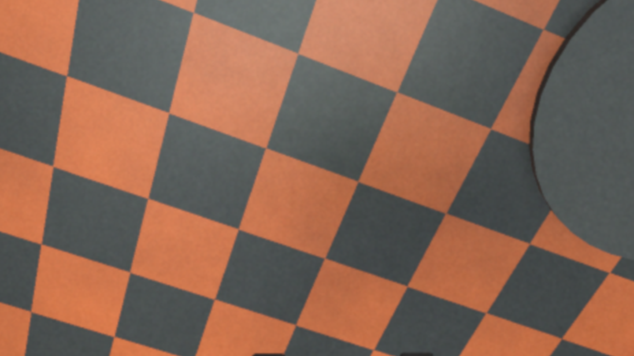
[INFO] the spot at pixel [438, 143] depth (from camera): 6.1in
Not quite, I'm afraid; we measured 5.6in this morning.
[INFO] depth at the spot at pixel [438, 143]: 5.6in
